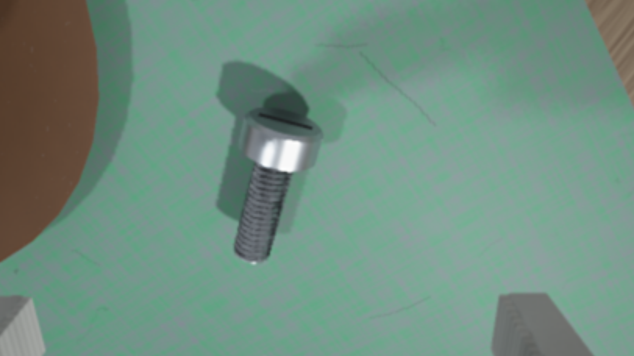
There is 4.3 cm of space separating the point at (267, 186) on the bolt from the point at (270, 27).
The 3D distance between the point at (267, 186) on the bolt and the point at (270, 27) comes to 4.3 cm.
